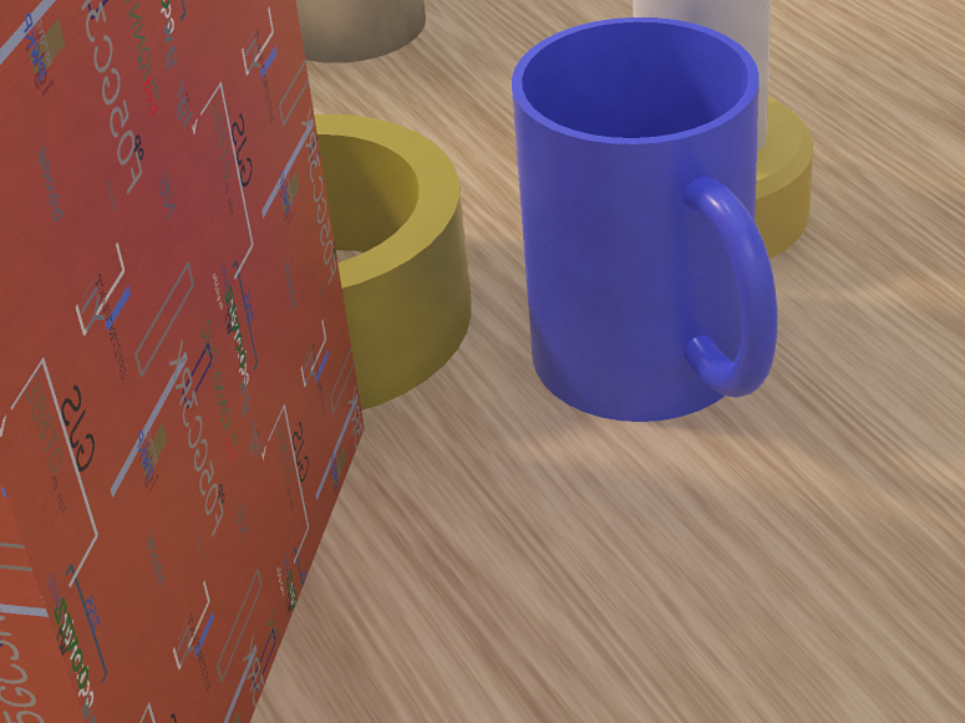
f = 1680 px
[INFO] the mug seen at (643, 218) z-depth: 18 in.
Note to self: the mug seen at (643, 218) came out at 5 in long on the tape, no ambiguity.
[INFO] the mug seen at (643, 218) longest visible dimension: 5 in.
